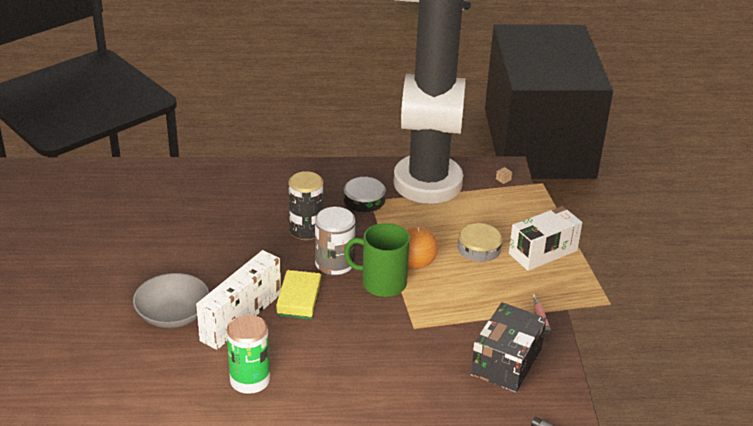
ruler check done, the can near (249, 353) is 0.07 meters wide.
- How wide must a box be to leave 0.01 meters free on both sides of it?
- 0.09 meters
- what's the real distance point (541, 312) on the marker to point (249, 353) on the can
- ~0.6 meters
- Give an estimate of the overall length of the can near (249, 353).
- ~0.14 meters
